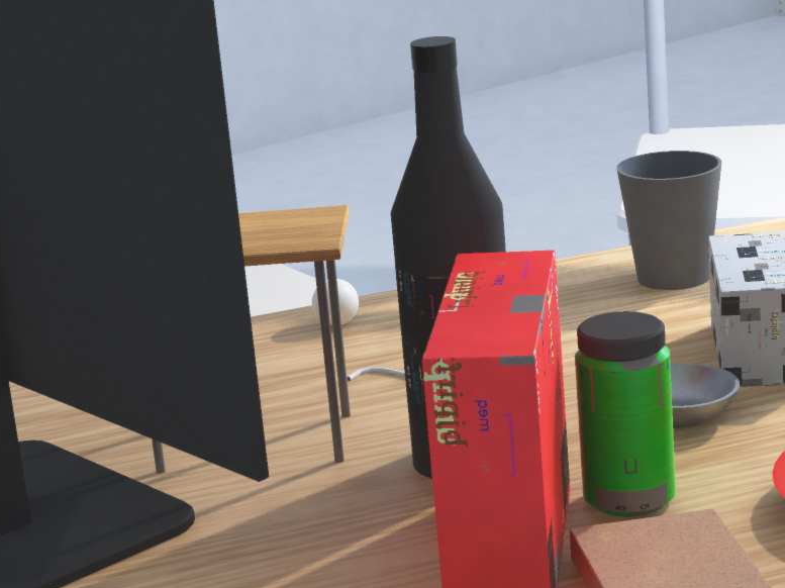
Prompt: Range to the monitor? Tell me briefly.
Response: The camera sees the monitor at a depth of 1309 millimeters.

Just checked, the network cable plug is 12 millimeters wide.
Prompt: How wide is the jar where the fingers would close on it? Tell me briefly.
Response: The width of the jar is 60 millimeters.

